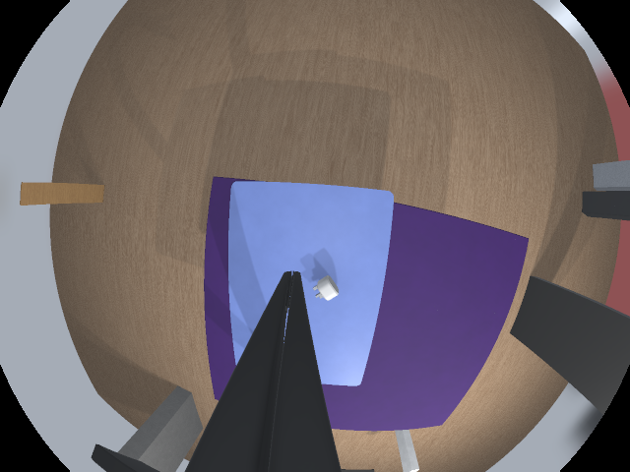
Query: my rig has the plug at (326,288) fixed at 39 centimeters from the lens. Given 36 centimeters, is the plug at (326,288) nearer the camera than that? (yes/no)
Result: no
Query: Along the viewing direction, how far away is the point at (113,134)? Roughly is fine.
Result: approximately 111 centimeters
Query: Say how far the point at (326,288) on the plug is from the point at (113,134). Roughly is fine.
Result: approximately 221 centimeters
